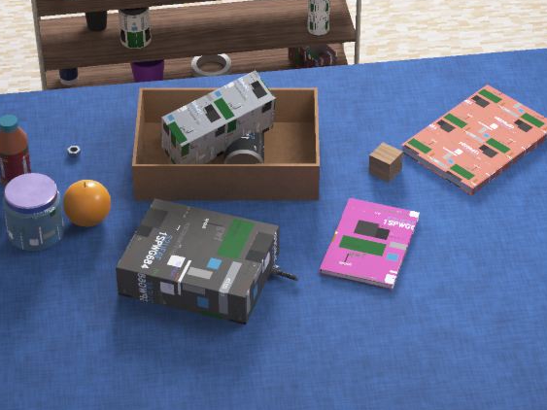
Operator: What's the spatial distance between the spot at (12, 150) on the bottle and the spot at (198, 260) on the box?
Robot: ~0.38 metres
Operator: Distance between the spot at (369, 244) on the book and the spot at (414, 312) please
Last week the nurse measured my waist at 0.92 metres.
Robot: ~0.15 metres
